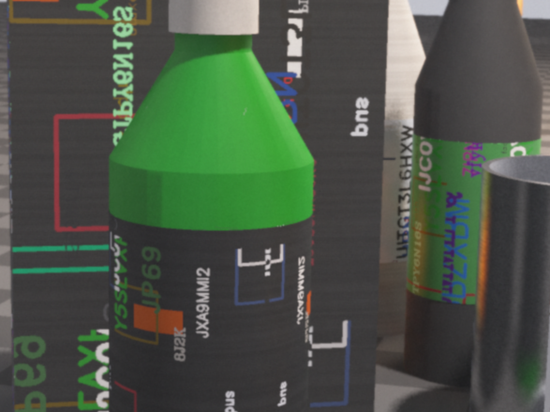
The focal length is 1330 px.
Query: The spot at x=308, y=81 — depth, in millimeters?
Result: The camera sees the spot at x=308, y=81 at a depth of 534 millimetres.
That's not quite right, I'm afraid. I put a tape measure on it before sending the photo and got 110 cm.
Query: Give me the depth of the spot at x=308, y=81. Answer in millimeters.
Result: The range from the camera to the spot at x=308, y=81 is 1100 millimetres.
